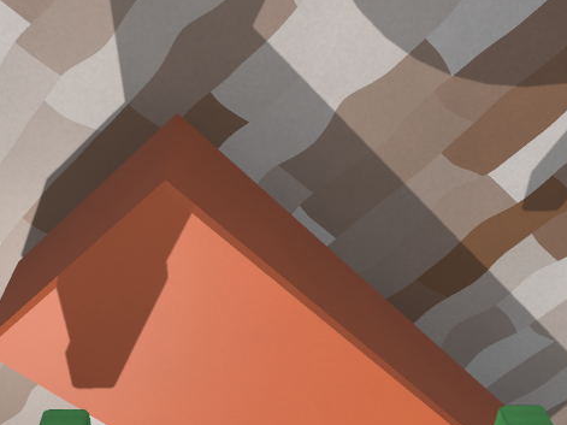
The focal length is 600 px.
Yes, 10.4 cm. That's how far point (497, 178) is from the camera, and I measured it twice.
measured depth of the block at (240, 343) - 9 cm.
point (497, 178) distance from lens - 10.4 cm.
